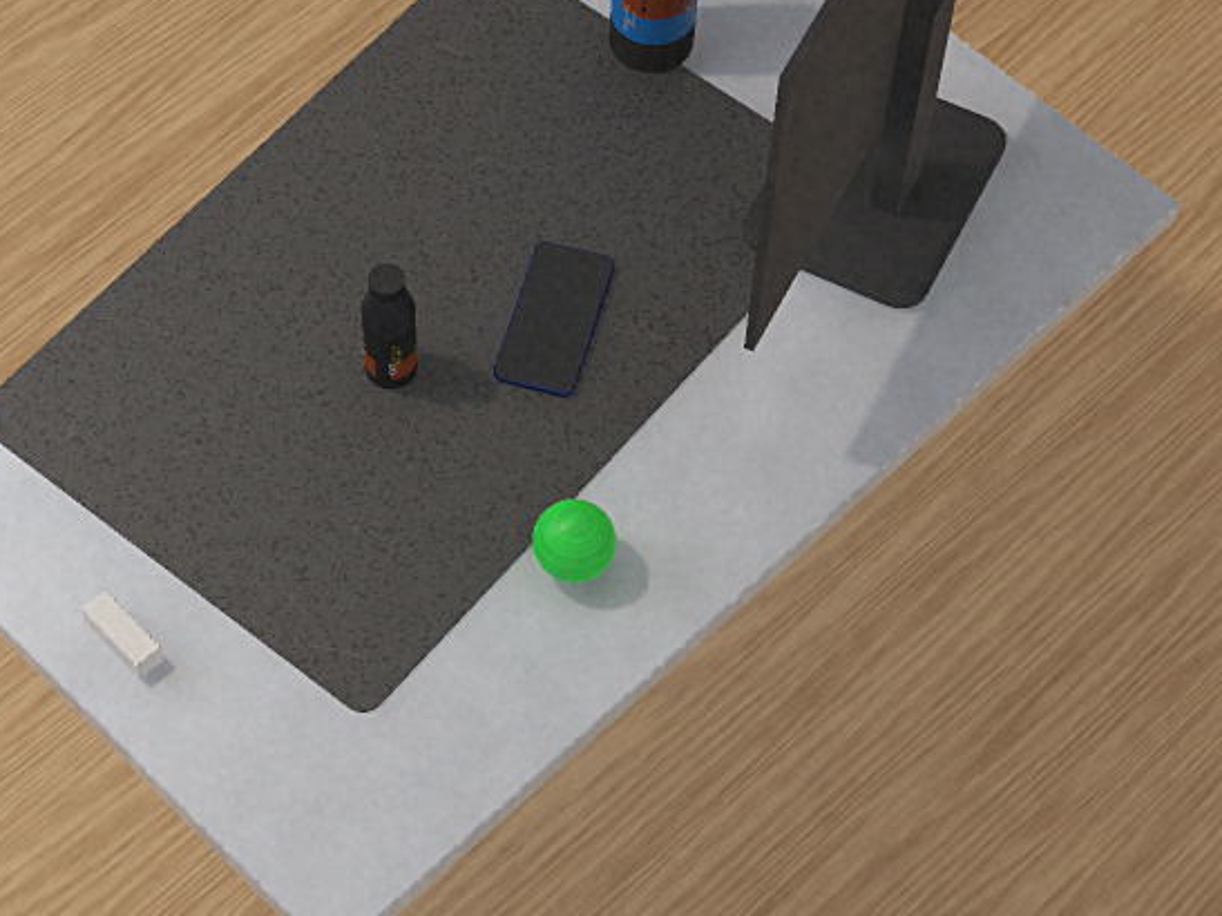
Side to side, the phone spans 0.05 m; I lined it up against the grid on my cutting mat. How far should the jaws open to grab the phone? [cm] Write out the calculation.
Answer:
Real span = 5.0 cm (as stated)
So the width is 5.0 cm.
